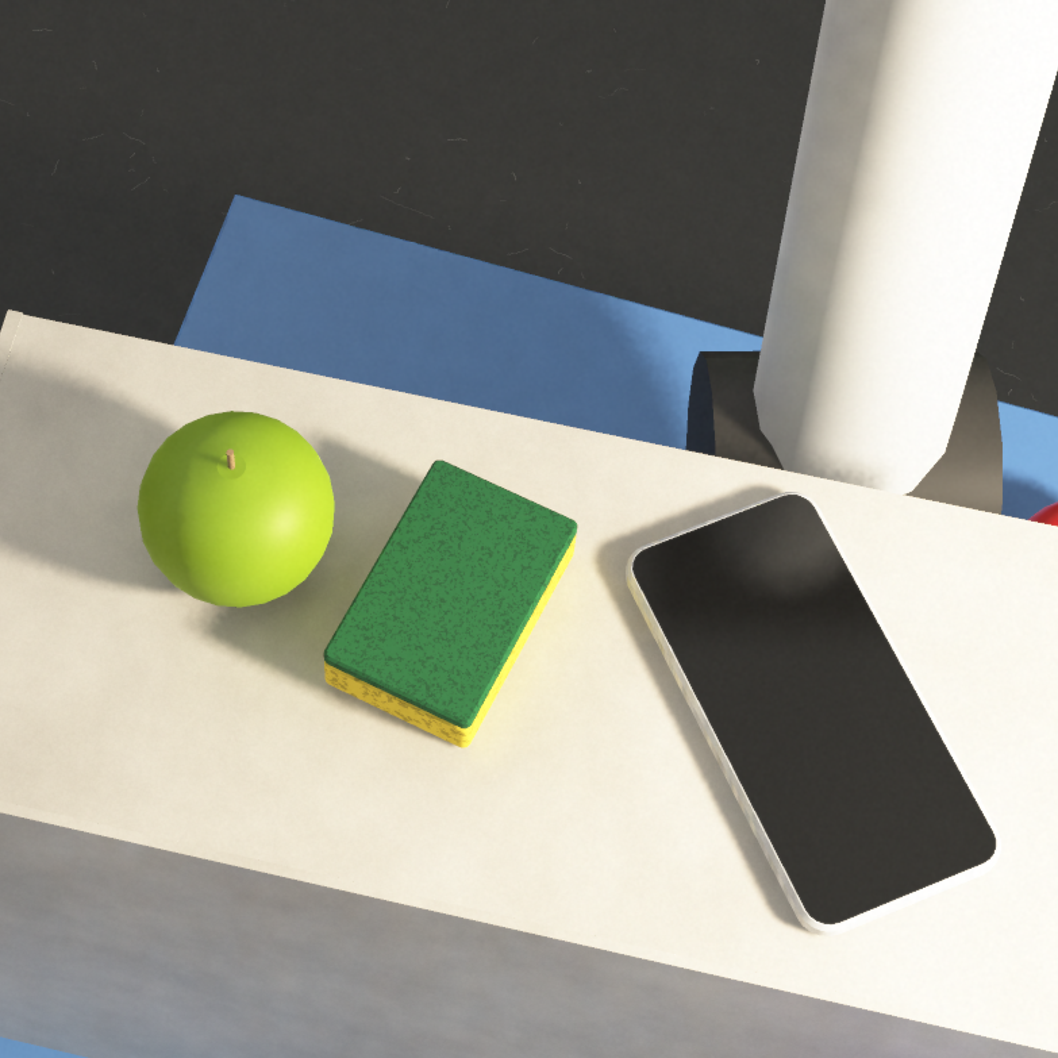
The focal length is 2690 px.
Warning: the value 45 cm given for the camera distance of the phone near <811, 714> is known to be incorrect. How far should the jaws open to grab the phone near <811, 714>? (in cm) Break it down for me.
Depth ≈ 93.5 cm
Edges: (716, 759), (905, 663)
Size in the image = √((905 − 716)² + (759 − 663)²) = 212 px
Real size = depth × size in the image / focal length = 93.5 × 212 / 2690 = 7.4 cm
